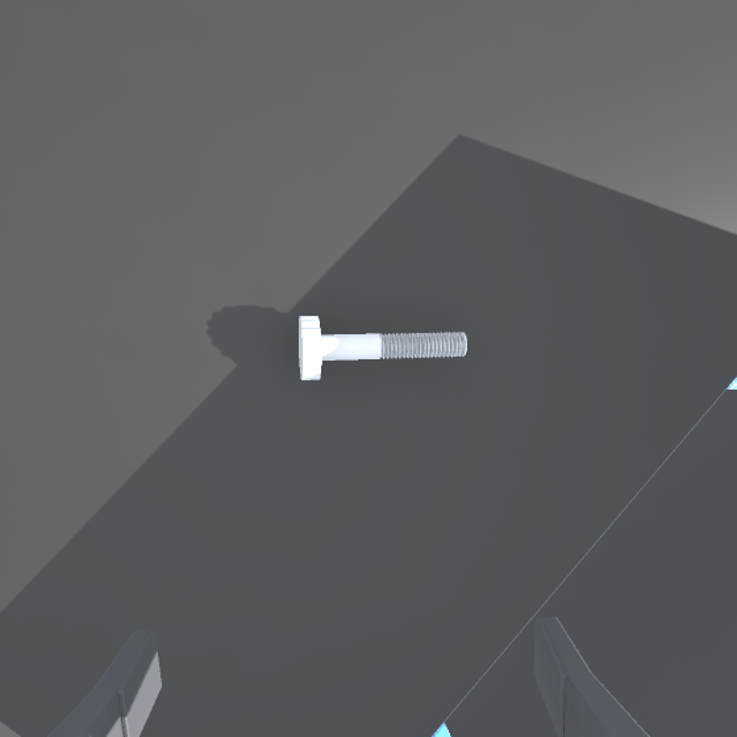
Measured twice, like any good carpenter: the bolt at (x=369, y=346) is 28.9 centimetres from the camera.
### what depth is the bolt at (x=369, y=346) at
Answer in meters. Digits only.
0.289

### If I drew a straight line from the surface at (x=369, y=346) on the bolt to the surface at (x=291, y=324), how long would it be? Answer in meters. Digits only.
0.043

